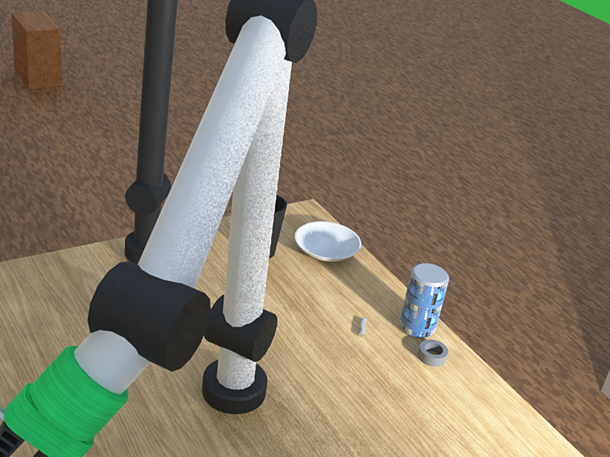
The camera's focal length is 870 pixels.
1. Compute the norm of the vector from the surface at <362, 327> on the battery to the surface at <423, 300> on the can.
12 cm
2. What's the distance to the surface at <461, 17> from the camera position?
598 cm
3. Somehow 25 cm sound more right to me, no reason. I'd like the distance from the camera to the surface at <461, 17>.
598 cm
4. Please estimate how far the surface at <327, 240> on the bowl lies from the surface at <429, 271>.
31 cm
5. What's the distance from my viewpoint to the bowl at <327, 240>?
175 cm
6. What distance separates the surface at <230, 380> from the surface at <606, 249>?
269 cm
